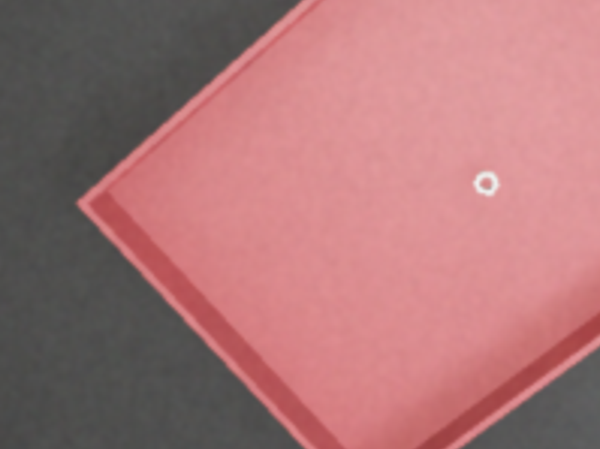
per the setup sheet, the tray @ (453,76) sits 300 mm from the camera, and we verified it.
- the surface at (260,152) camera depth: 324 mm
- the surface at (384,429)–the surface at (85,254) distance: 136 mm
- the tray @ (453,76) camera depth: 300 mm
